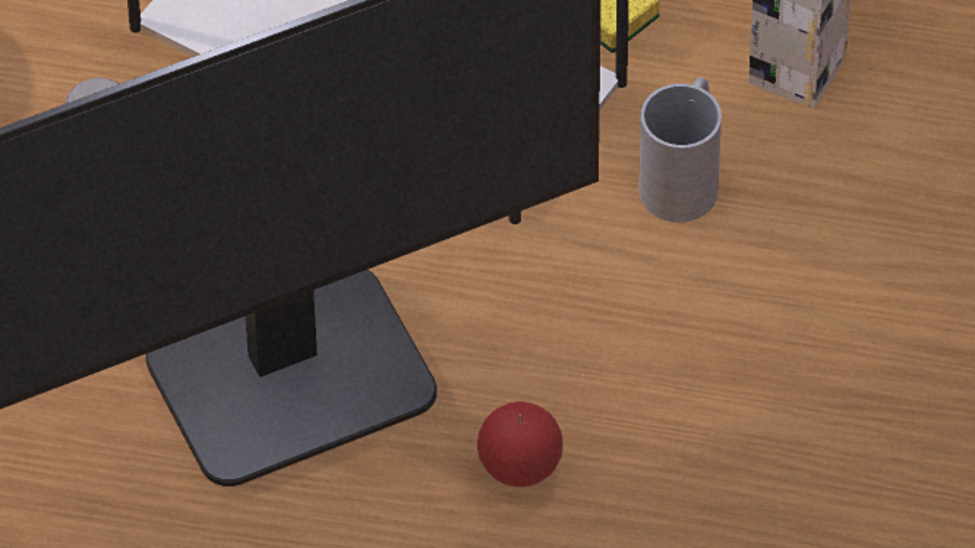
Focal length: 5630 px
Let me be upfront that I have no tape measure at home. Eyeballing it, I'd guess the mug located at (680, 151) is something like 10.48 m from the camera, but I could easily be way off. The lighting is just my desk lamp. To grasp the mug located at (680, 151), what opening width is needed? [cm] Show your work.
Distance ≈ 496.7 cm
Edges: (640, 150), (719, 150)
Apparent size = 719 - 640 = 79 px
Actual size = distance · apparent size / focal length = 496.7 · 79 / 5630 = 7.0 cm
